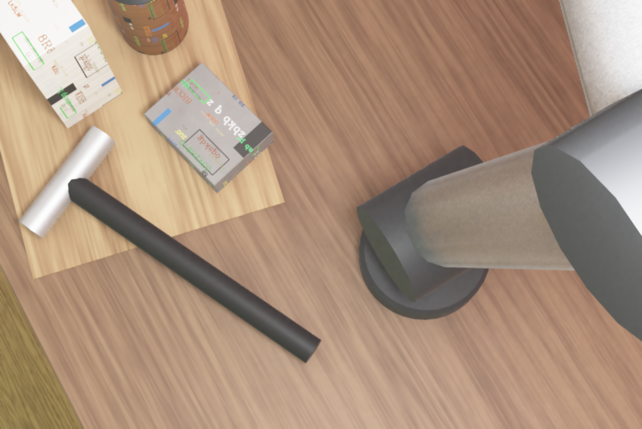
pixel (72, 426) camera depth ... 180 cm.
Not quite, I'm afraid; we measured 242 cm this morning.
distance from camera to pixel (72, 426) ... 242 cm.
